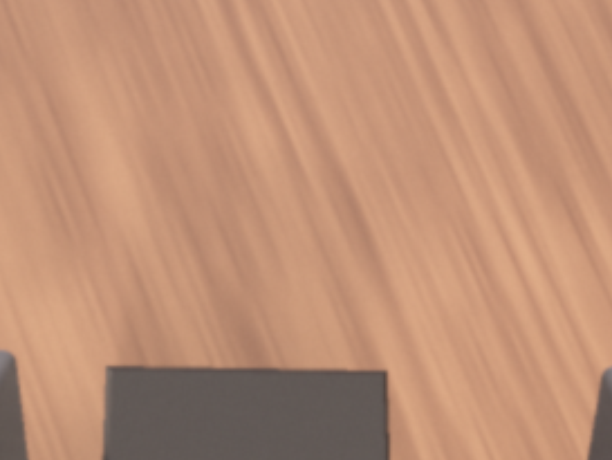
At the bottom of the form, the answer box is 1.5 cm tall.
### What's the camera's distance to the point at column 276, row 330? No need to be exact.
17 cm

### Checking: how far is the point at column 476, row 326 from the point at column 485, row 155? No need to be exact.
3 cm

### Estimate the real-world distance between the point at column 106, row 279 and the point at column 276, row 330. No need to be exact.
3 cm

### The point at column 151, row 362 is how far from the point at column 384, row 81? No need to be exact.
7 cm

